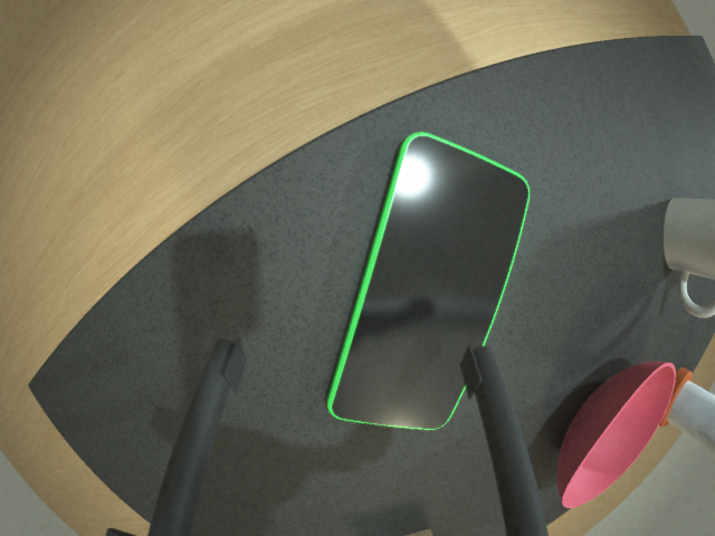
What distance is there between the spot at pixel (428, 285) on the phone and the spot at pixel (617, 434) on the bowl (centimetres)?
27.8 cm

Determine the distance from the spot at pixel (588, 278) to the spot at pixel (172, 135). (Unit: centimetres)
100.1 cm

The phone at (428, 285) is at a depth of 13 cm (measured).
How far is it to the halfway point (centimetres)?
6.5 cm

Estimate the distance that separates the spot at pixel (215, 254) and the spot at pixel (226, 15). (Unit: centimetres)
108 cm

